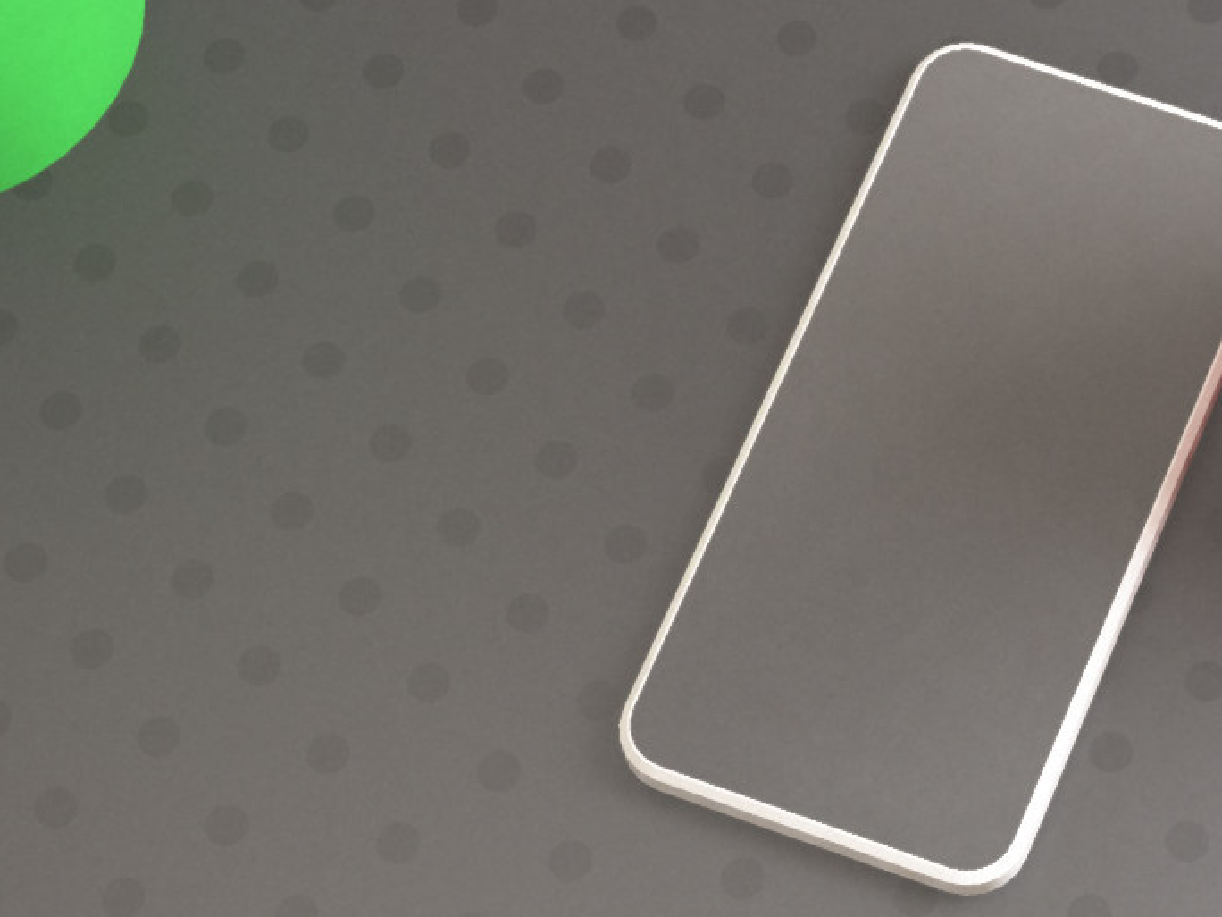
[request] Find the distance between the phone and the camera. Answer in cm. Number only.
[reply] 100.7
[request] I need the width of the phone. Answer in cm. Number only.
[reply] 7.7
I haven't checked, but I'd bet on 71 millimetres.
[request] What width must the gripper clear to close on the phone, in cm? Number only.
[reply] 7.7
